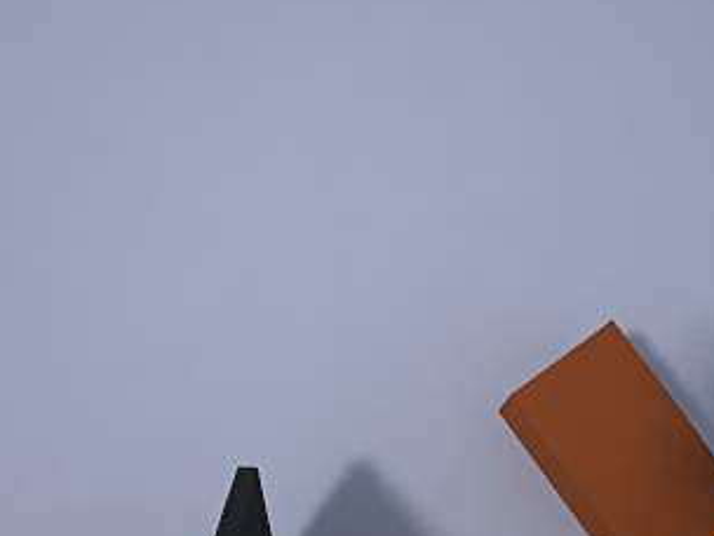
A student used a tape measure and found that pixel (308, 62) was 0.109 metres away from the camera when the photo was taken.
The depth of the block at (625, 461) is 0.065 metres.
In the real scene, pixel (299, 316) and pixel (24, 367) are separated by 0.047 metres, point to point.
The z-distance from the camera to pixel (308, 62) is 0.109 metres.
